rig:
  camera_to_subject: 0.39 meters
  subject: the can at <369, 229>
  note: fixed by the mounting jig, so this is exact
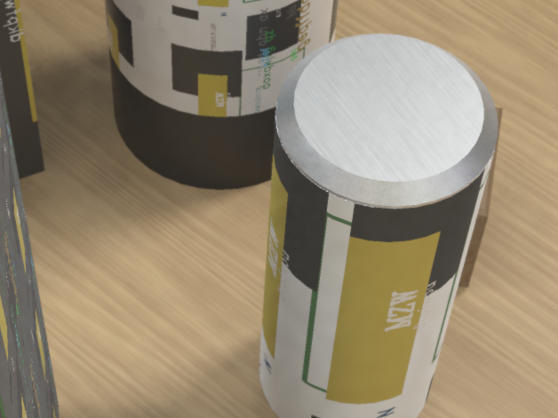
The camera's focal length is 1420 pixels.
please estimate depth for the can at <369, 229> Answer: 0.39 meters
